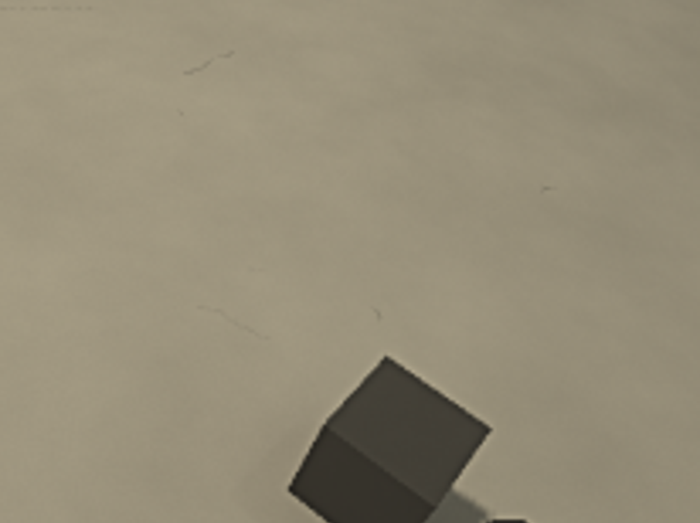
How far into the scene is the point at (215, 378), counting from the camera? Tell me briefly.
It's 9in away.

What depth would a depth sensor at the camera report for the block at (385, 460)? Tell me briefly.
About 7in from the camera.

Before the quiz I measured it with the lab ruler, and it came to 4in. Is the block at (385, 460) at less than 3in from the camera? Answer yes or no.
No.

